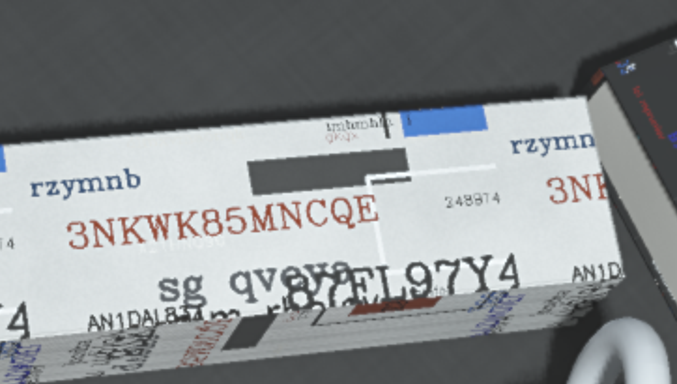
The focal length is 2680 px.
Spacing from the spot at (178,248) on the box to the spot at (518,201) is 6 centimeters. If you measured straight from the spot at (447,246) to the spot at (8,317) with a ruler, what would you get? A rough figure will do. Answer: 8 centimeters
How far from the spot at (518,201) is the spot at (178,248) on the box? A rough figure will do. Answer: 6 centimeters
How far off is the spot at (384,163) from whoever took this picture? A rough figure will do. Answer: 45 centimeters
